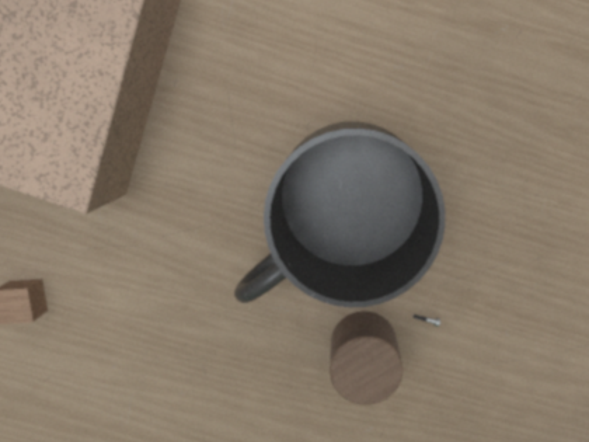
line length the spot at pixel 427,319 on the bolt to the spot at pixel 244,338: 12 centimetres.
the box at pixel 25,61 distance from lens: 34 centimetres.
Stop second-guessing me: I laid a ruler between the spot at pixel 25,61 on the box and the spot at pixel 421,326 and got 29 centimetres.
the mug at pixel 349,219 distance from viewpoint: 44 centimetres.
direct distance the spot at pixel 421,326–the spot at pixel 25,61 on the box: 29 centimetres.
